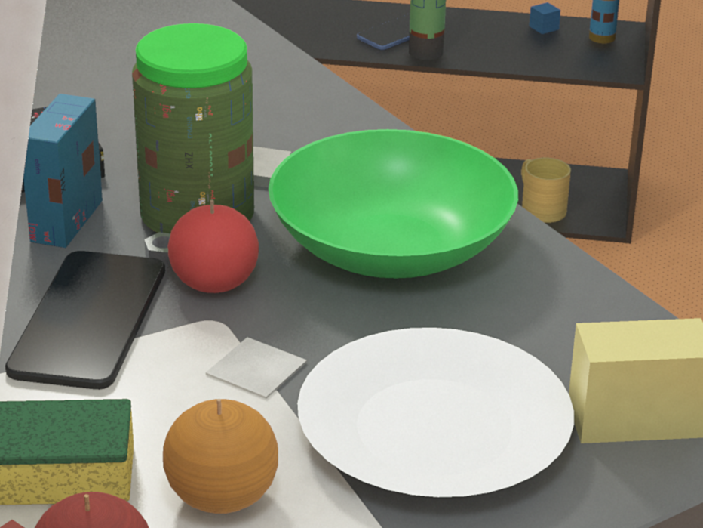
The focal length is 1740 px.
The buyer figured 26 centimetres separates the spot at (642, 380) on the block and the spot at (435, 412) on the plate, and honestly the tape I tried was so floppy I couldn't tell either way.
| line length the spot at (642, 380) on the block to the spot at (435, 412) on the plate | 13.8 centimetres |
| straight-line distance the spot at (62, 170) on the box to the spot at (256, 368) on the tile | 22.6 centimetres |
